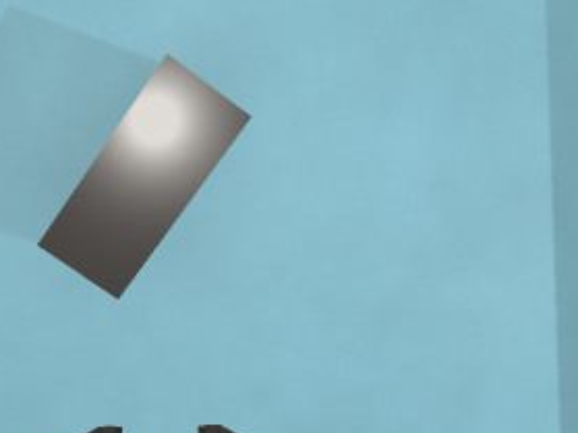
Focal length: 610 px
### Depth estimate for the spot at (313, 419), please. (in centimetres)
28.9

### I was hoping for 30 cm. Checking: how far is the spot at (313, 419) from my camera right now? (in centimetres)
28.9

